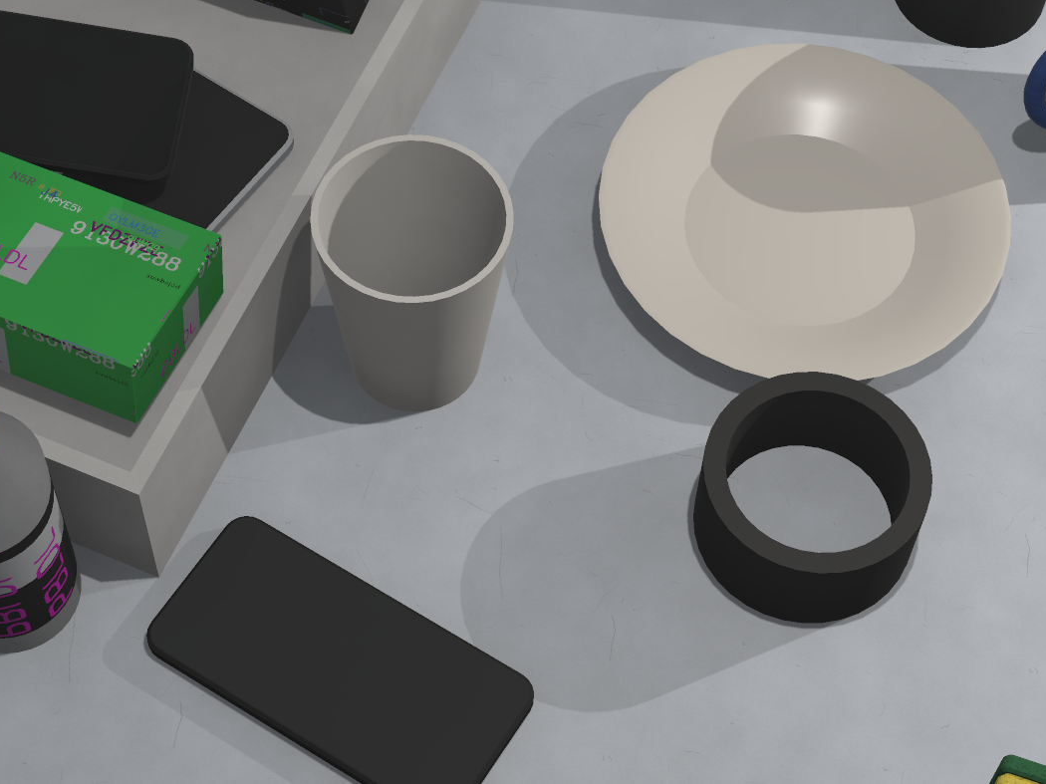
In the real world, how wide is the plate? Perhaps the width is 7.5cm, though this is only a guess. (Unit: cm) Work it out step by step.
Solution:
Distance ≈ 107.7 cm
Edges: (599, 206), (1010, 216)
Apparent size = √((1010 − 599)² + (216 − 206)²) = 411 px
Focal length ≈ 2380 px
True size = distance × apparent size / focal length = 107.7 × 411 / 2380 = 18.6 cm
